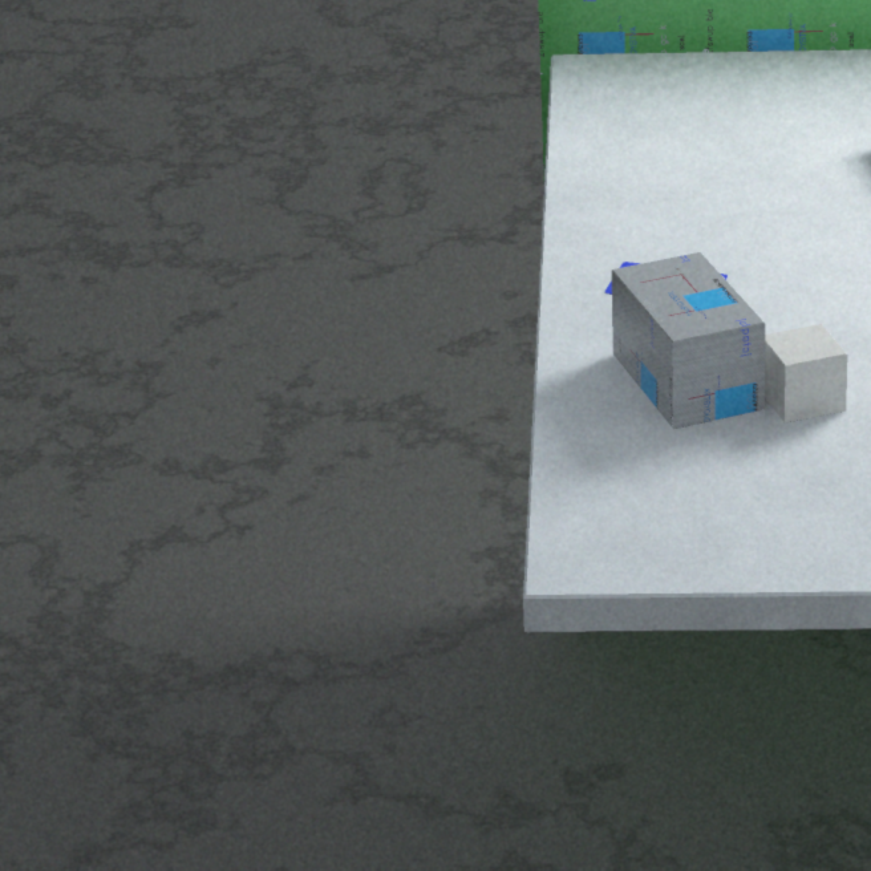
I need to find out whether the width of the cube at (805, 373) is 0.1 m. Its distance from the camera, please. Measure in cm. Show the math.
Real size ≈ 5.9 cm
Edges: (764, 380), (845, 365)
Size in pixels = √((845 − 764)² + (380 − 365)²) = 82 px
Focal length ≈ 3080 px
Distance = focal length × real size / size in pixels = 3080 × 5.9 / 82 = 221.6 cm
